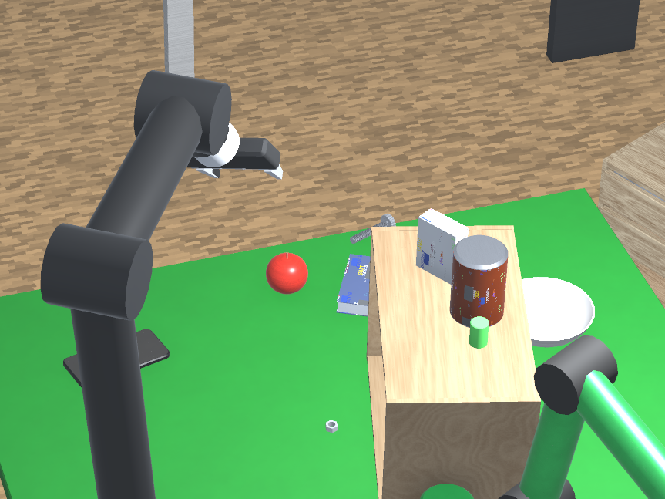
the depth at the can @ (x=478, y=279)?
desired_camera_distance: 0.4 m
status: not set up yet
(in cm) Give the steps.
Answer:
Real size ≈ 10.9 cm
Opposite edges: (475, 316), (482, 235)
Size in pixels = √((482 − 475)² + (316 − 235)²) = 81 px
Focal length ≈ 2620 px
Depth = focal length × real size ÷ size in pixels = 2620 × 10.9 ÷ 81 = 352.6 cm
